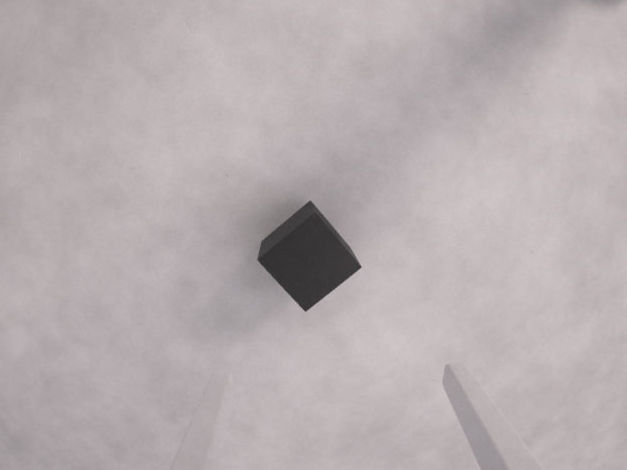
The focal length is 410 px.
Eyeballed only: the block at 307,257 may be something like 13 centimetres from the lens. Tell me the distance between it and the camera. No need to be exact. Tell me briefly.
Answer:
21 centimetres or so.
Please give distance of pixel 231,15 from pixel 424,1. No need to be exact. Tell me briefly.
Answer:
About 12 centimetres apart.
